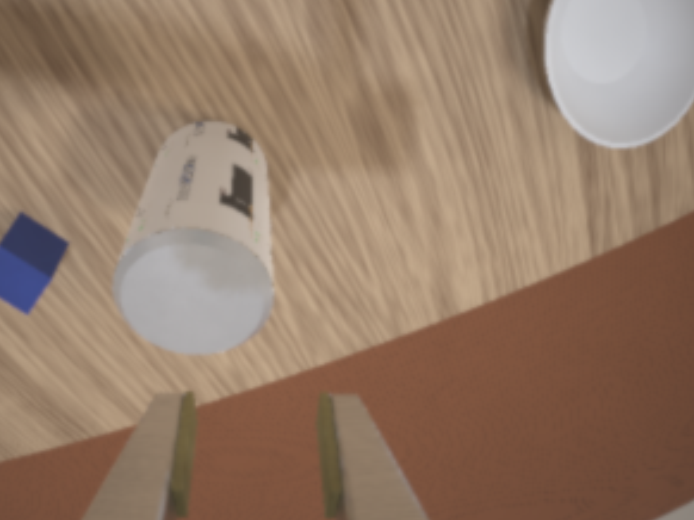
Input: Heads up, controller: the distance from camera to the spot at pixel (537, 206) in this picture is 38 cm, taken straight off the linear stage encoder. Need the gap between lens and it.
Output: The stated value is 38 cm.
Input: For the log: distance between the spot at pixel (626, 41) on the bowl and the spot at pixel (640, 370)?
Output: 246.5 cm
